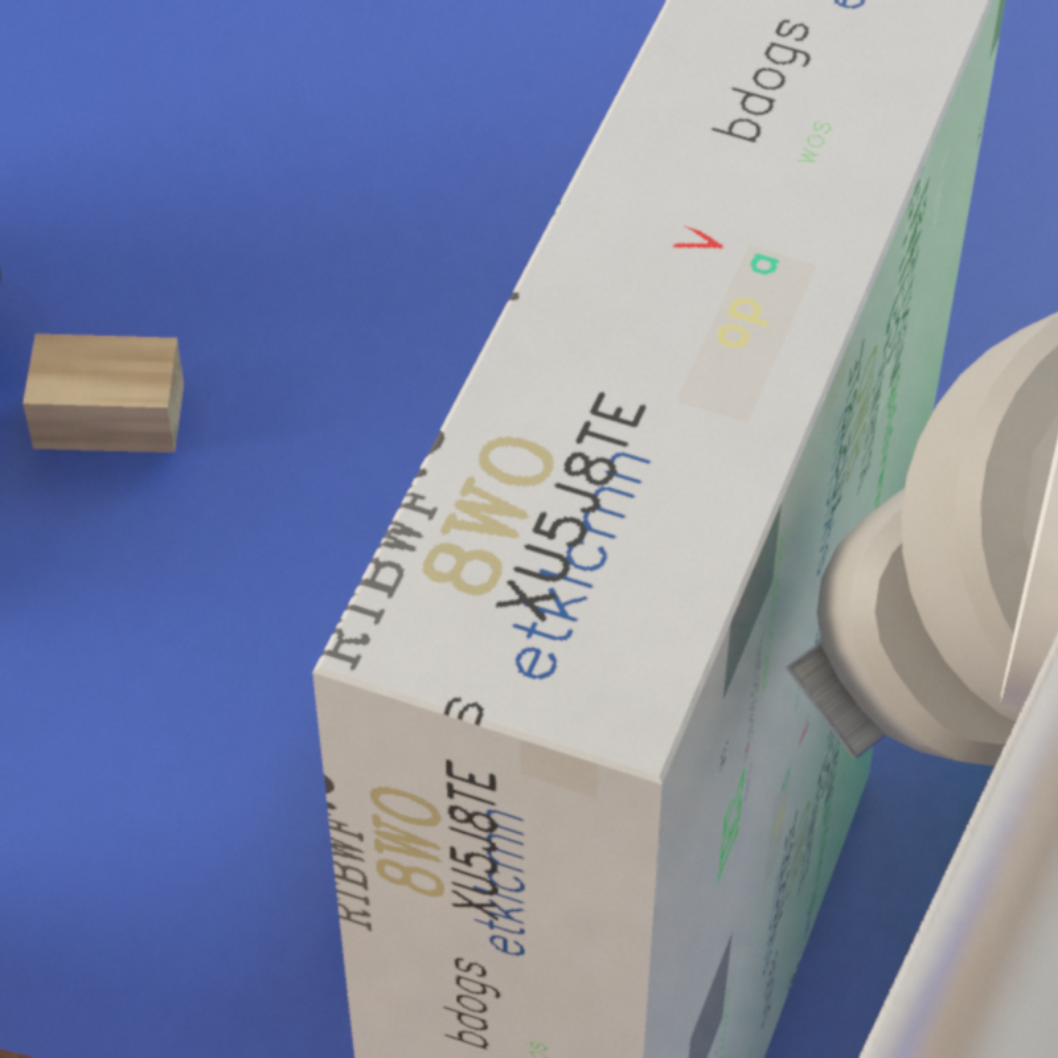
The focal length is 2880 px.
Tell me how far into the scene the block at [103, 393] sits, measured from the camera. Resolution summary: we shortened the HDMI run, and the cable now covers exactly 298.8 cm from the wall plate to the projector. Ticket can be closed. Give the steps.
Real size ≈ 4.4 cm
Opposite edges: (25, 390), (181, 395)
Apparent size = √((181 − 25)² + (395 − 390)²) = 156 px
Depth = focal length × real size ÷ apparent size = 2880 × 4.4 ÷ 156 = 81.2 cm
